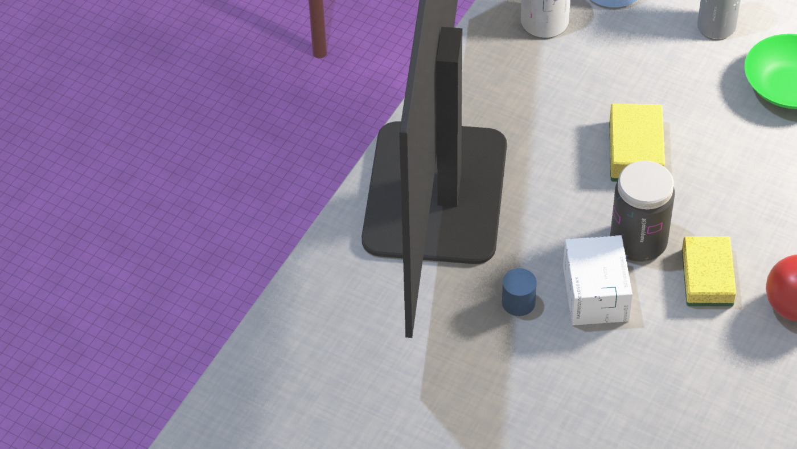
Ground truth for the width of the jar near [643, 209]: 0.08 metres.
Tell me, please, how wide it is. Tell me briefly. The width across the jar near [643, 209] works out to 0.08 metres.
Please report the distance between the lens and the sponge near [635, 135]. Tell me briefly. The sponge near [635, 135] sits 2.88 metres from the camera.
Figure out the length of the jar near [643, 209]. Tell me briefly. The true length of the jar near [643, 209], not its pixel size, is 0.15 metres.
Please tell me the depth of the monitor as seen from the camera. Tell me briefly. The monitor is at a depth of 2.78 metres.
